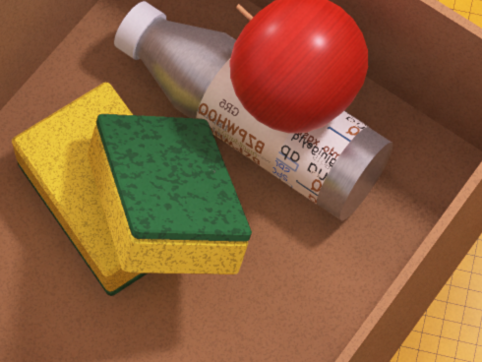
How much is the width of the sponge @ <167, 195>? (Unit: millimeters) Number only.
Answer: 66
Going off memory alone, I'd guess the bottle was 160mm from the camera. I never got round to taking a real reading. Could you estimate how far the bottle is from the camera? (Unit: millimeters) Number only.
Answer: 974
